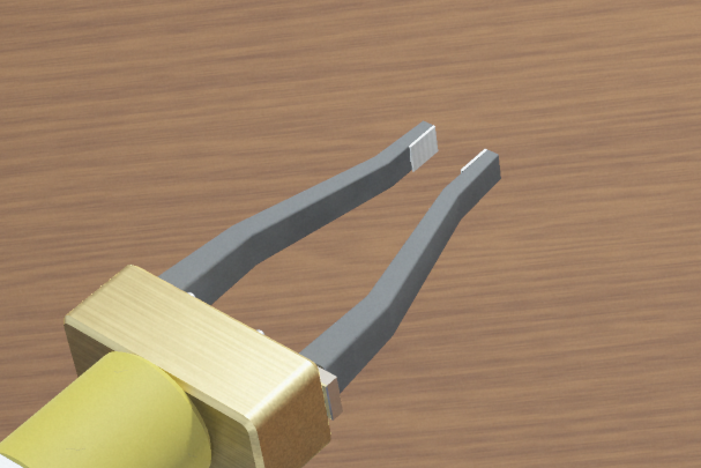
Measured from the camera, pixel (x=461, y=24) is 2.11 m away.
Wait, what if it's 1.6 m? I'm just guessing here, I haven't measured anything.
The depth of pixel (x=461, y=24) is 2.11 m.
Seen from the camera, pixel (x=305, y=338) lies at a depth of 2.02 m.
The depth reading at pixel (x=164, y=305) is 0.85 m.
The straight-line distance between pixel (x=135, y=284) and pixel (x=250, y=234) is 0.05 m.
